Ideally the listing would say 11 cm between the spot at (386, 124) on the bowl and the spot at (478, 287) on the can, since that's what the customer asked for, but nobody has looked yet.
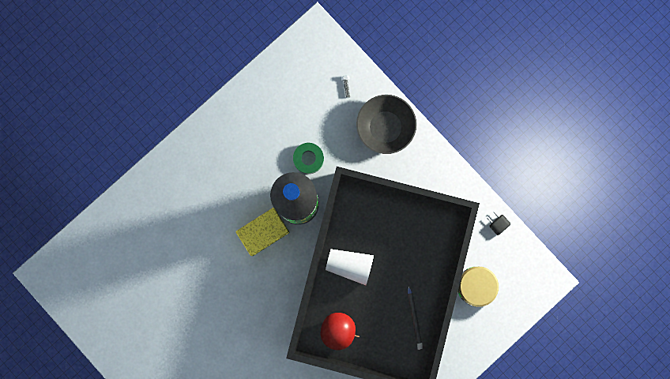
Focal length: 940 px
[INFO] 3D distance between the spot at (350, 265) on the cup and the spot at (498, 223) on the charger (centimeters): 33
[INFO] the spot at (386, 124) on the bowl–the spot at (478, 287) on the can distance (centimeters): 40
